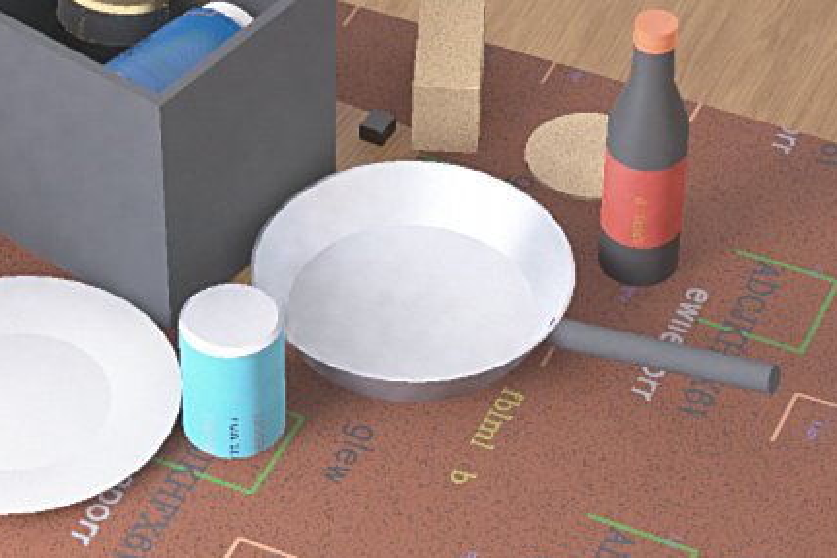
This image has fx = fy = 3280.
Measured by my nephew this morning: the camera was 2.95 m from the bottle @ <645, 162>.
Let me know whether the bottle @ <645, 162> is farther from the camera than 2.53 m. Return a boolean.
true
